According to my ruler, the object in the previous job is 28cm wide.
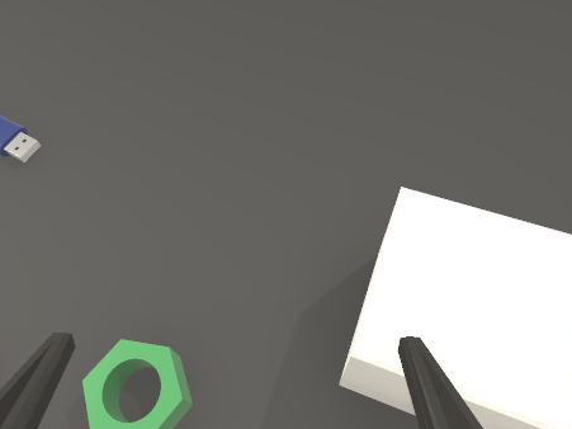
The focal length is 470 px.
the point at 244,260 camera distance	20.2cm
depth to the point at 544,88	23.8cm
